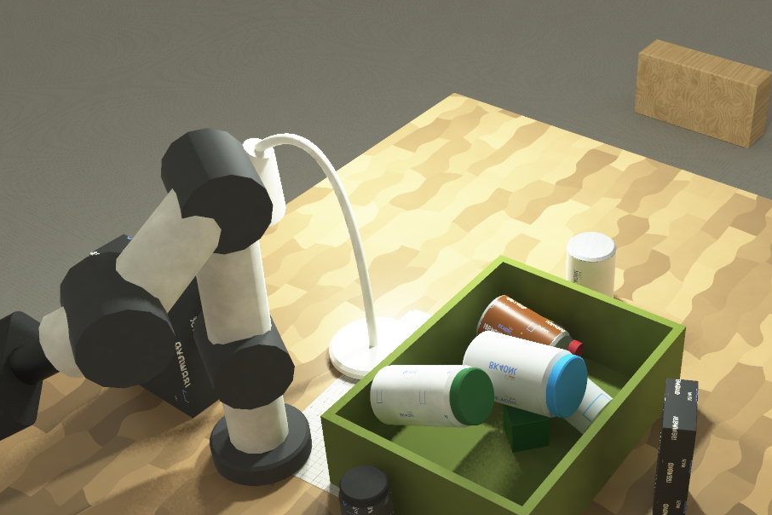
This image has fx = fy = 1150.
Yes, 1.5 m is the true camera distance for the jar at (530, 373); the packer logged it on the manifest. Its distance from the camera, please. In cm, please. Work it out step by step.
Depth = 150.0 cm (given)
So the depth is 150.0 cm.
